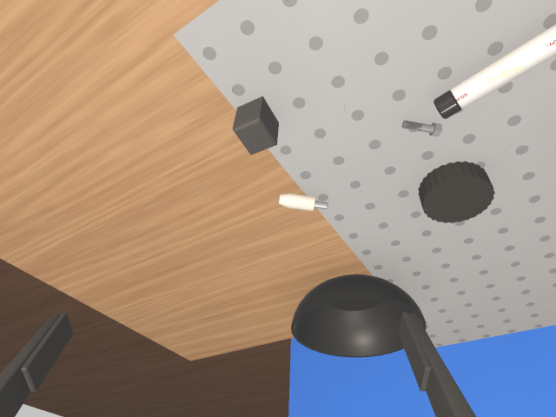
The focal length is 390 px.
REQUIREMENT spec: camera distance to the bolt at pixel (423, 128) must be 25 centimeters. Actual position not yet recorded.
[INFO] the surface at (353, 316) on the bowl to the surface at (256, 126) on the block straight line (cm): 26.6
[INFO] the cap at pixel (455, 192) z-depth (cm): 26.5
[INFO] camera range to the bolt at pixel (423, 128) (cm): 23.9
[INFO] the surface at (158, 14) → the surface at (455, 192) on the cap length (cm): 21.4
